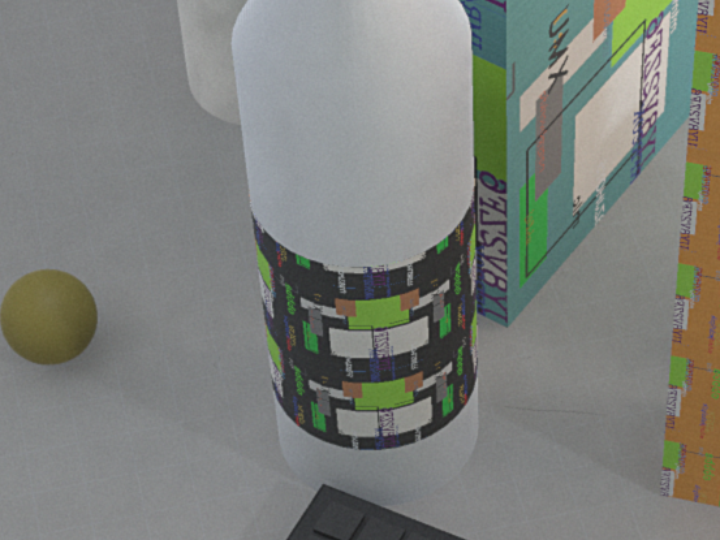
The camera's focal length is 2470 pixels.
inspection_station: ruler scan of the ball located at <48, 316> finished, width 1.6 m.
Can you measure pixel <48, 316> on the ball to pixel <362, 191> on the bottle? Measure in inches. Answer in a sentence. That's roughly 9 inches.
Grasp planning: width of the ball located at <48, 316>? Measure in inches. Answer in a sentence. I think there's been a mix-up: it looks like 1.6 inches, not 1.6 m.
